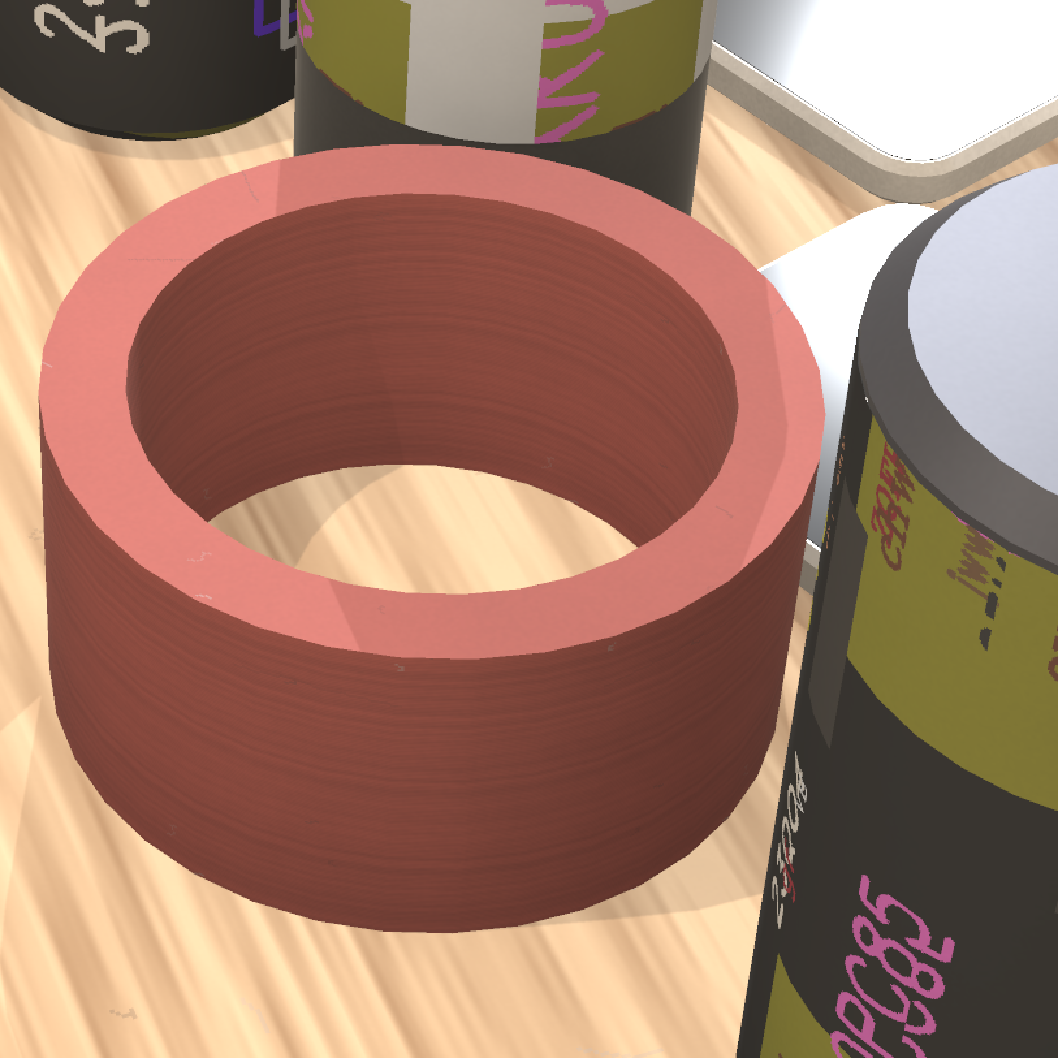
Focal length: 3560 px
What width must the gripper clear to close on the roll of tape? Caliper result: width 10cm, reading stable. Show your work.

True size ≈ 10.0 cm, as given
So the width is 10.0 cm.
